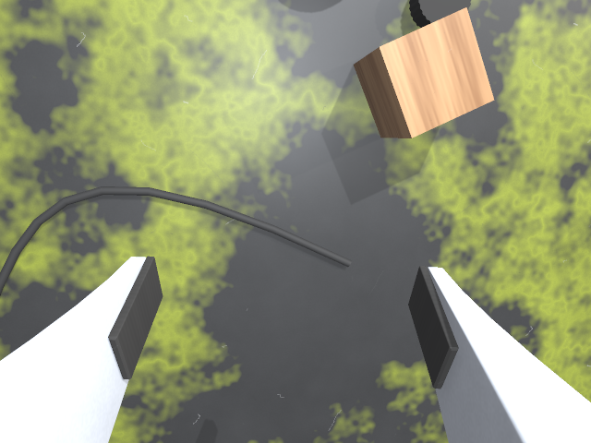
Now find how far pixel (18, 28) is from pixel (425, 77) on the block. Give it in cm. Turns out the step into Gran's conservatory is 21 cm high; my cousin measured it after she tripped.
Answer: 22.4 centimeters
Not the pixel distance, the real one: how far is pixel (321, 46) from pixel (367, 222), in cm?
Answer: 11.6 centimeters
